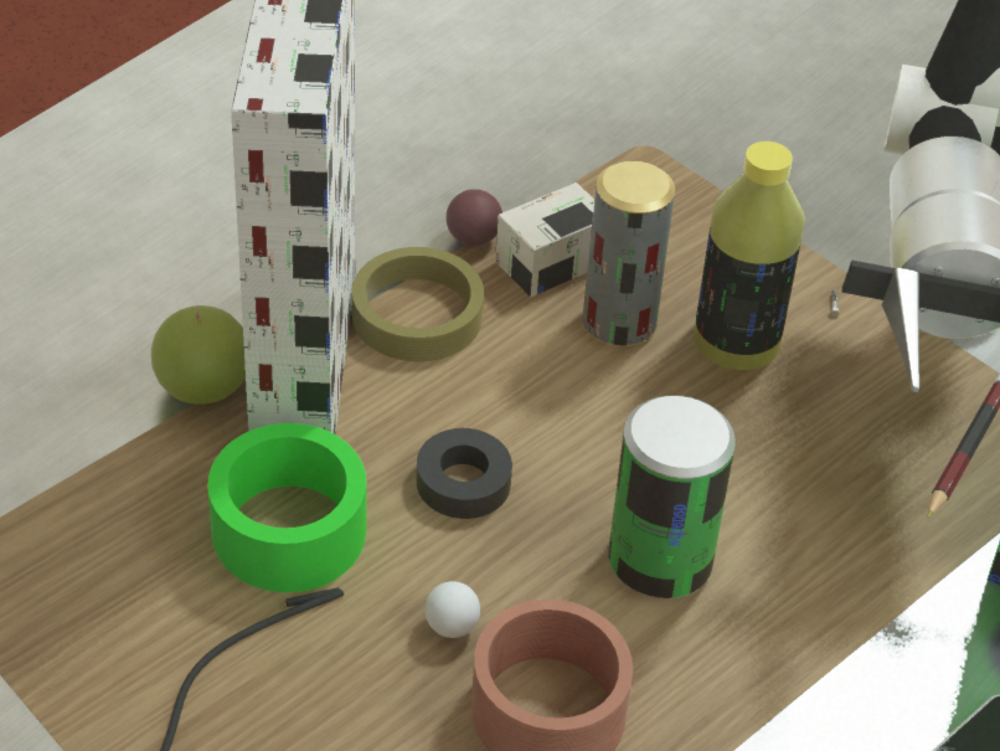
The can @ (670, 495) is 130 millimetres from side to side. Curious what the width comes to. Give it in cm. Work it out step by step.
Real size = 13.0 cm, as given
Answer: 13.0 cm
